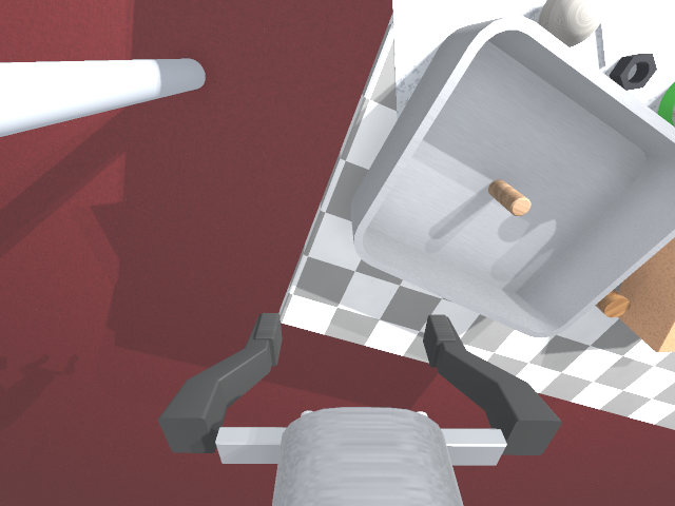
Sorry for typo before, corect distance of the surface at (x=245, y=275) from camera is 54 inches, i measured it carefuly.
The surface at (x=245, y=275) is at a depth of 54 inches.
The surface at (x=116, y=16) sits 36 inches from the camera.
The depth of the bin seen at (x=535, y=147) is 11 inches.
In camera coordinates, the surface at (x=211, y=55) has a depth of 38 inches.
